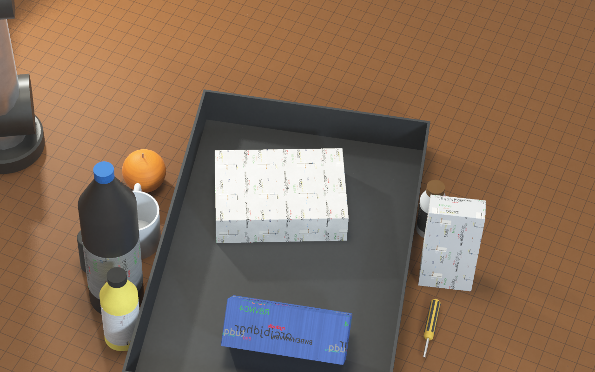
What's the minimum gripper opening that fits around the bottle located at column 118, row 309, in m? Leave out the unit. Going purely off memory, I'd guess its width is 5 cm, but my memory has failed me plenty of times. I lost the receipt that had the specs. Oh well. 0.06
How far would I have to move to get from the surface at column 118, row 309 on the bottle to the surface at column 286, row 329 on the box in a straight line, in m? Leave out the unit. 0.26
